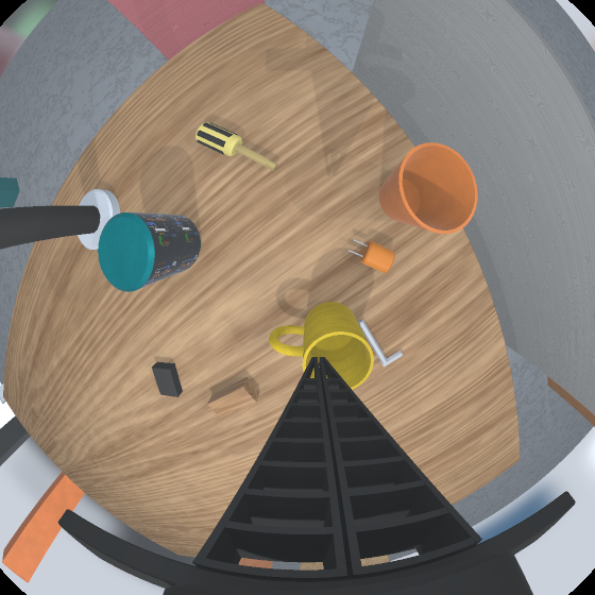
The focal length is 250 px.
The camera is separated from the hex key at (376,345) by 308 millimetres.
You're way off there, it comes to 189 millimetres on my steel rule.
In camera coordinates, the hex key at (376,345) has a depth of 189 millimetres.
